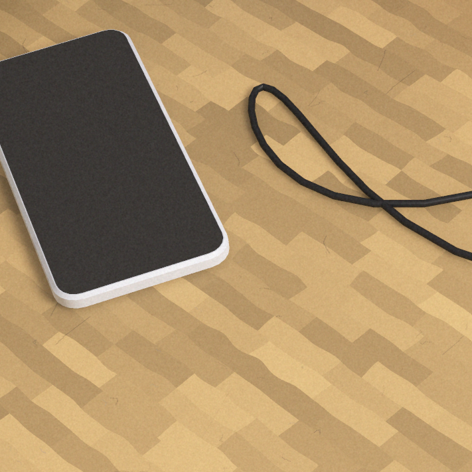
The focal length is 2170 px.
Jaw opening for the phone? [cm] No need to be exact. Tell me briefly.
About 8 cm across.

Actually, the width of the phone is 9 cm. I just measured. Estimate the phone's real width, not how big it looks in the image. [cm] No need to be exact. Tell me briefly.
According to the information above, 9 cm.

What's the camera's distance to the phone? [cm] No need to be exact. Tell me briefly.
Depth: 110 cm.

